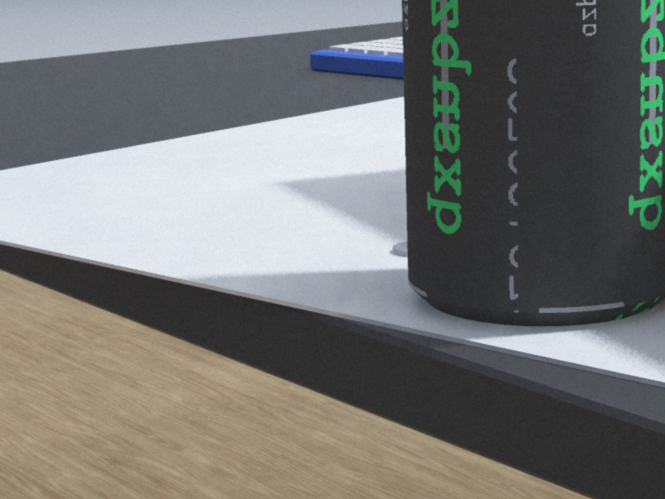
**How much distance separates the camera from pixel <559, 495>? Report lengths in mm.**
2254 mm

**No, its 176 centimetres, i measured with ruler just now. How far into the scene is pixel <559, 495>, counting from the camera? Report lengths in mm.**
1760 mm

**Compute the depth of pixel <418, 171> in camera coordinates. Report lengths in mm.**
428 mm

